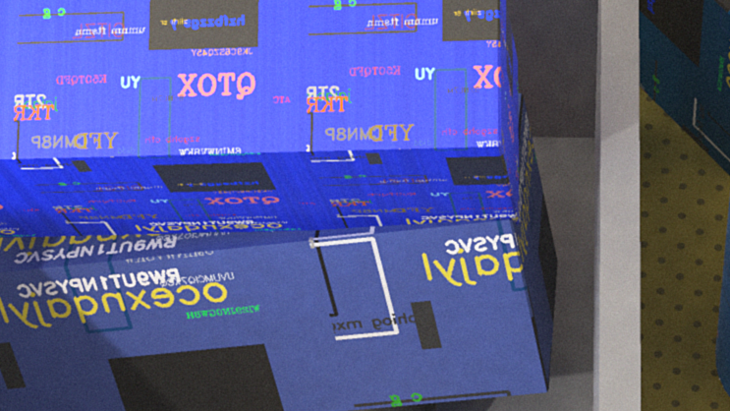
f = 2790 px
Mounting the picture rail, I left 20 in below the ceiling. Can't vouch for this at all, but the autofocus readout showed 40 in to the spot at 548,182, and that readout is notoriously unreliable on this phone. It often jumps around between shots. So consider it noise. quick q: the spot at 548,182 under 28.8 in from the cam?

No.

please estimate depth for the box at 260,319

38 in.

